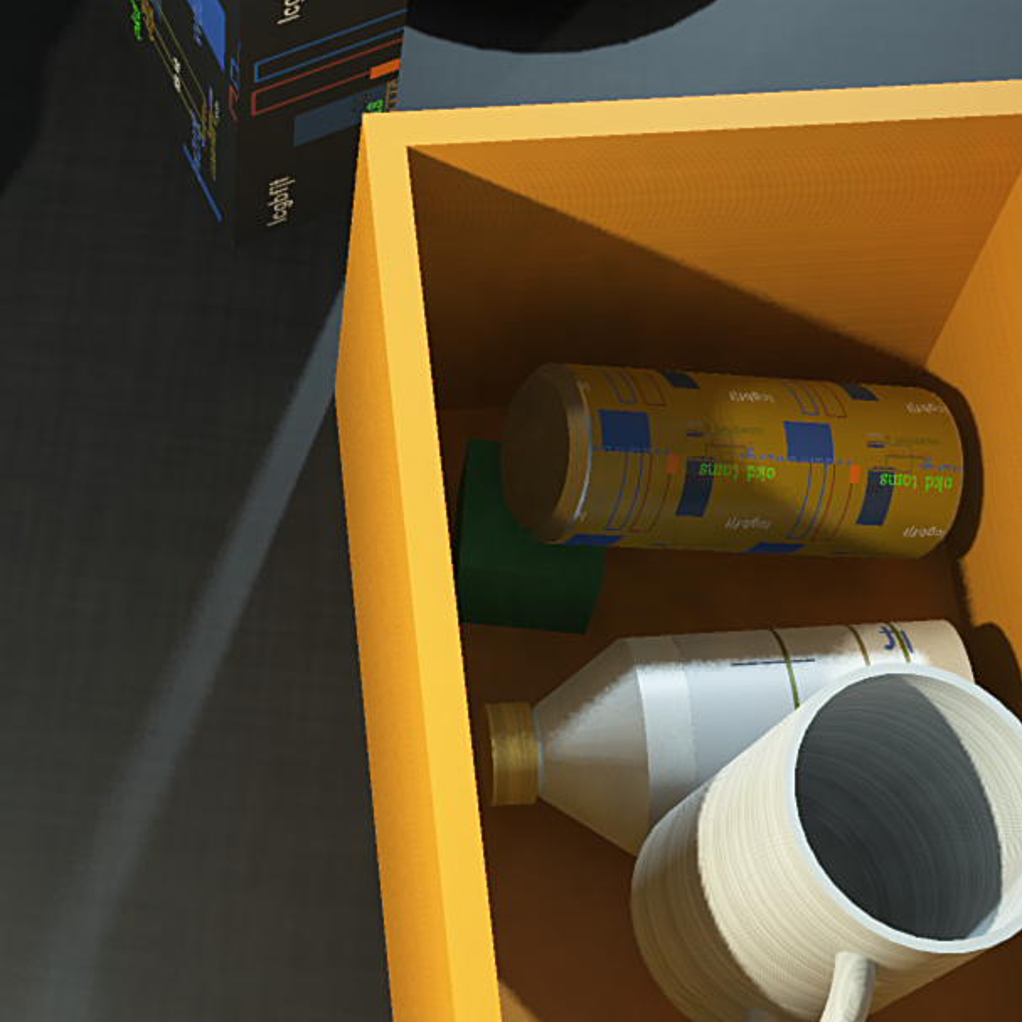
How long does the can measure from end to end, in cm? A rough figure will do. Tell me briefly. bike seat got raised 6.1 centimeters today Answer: Maybe 14 centimeters.
